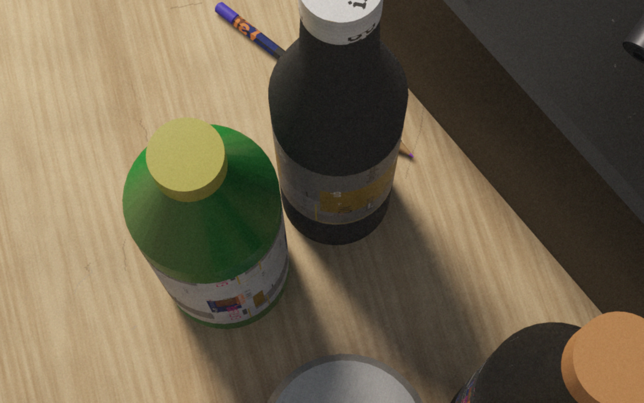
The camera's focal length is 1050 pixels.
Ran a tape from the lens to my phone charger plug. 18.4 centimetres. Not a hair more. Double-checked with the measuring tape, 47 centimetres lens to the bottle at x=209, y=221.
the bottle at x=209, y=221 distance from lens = 47 centimetres
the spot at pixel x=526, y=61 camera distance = 66.8 centimetres
